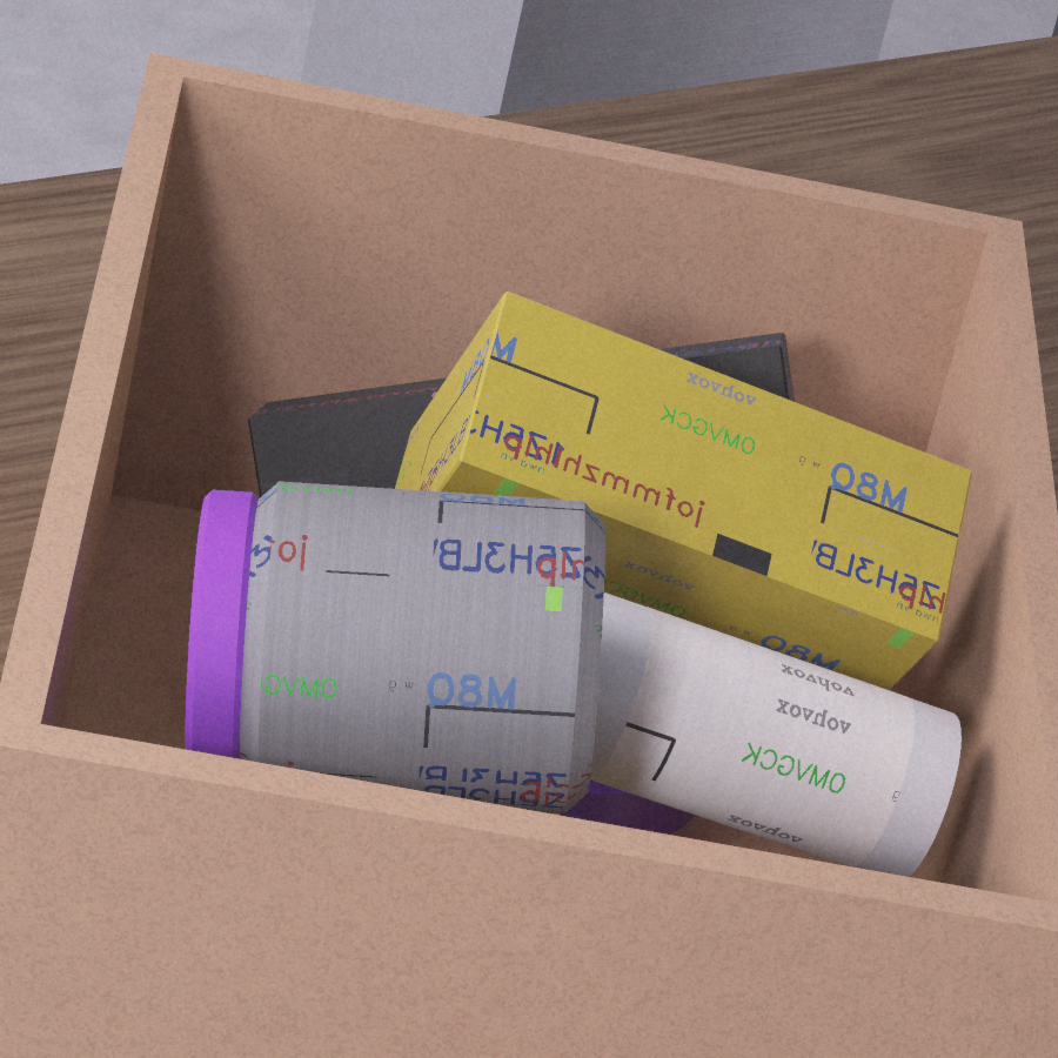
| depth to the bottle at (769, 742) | 1.3m. |
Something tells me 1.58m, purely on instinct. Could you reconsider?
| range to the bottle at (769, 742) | 1.3m. |
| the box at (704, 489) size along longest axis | 0.17m. |
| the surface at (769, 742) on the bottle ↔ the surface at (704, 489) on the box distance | 0.08m. |
